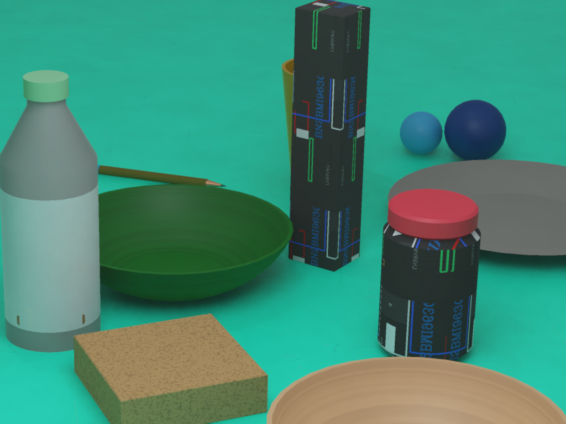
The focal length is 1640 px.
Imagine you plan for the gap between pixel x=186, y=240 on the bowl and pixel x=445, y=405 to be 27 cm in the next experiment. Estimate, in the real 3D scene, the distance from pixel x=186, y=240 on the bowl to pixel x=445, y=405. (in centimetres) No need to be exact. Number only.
34
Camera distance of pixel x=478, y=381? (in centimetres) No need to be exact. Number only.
102
